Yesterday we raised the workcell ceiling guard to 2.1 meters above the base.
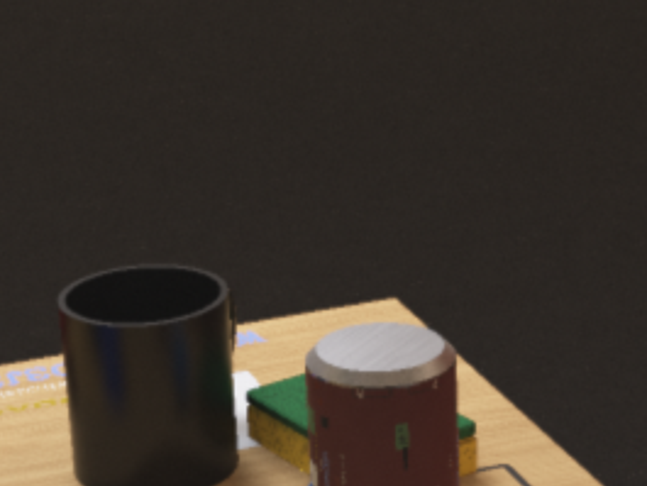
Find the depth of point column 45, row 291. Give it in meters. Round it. Its depth is about 3.66 meters.
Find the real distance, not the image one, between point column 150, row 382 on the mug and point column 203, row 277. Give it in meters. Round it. Close to 0.07 meters.
